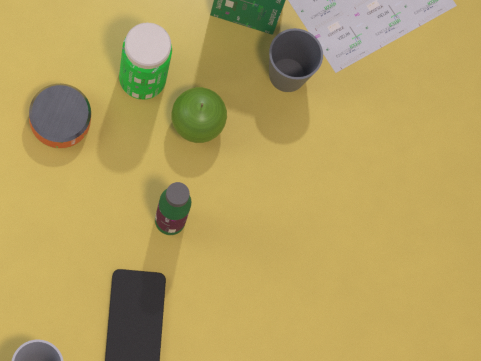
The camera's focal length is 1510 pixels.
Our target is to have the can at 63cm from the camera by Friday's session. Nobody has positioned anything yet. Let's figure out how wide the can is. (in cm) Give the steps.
Distance from the camera ≈ 205.7 cm
Edge pixels: (29, 115), (90, 115)
Apparent span = 90 - 29 = 61 px
Actual span = distance from the camera × apparent span / focal length = 205.7 × 61 / 1510 = 8.3 cm
